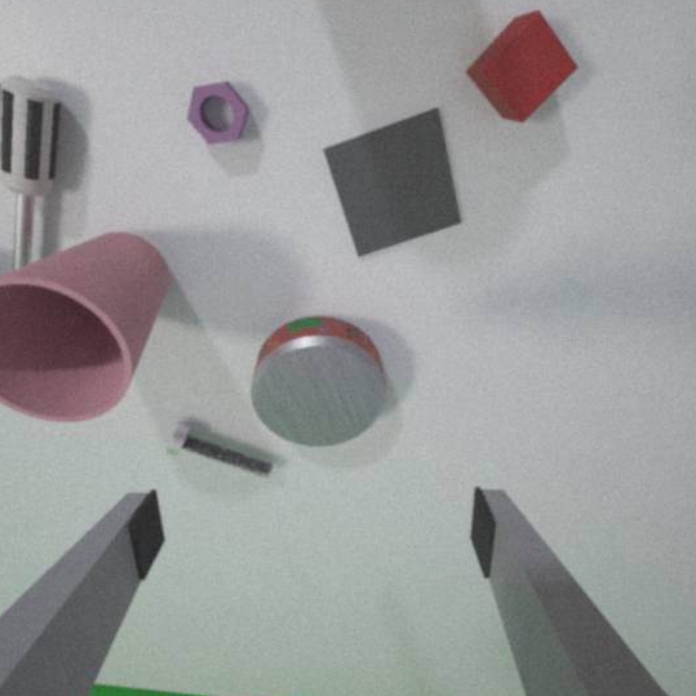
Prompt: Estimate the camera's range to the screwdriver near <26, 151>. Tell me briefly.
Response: Approximately 22.2 centimeters.

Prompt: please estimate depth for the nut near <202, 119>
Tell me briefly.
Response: Around 22.9 centimeters.

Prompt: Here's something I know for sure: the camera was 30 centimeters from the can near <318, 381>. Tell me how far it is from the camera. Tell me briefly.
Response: 30 centimeters, going by the figure you gave.

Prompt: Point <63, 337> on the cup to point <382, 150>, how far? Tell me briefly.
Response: 20.9 centimeters

